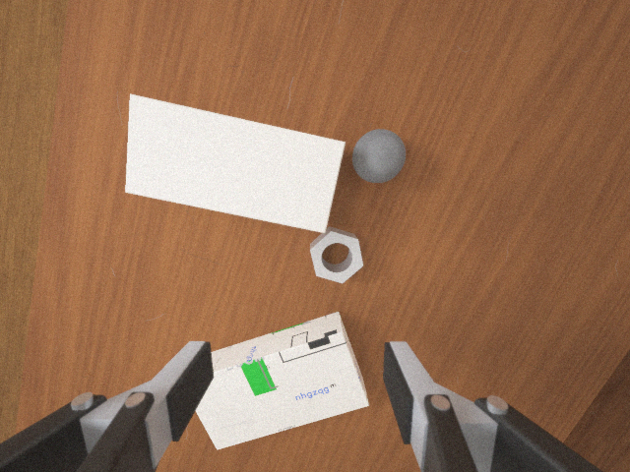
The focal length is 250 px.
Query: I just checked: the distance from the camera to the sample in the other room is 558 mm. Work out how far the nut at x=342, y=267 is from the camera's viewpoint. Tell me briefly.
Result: Estimated at 210 mm.
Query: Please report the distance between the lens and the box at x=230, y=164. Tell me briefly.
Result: Approximately 156 mm.
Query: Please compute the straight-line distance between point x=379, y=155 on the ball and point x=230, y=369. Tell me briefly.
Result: About 200 mm.
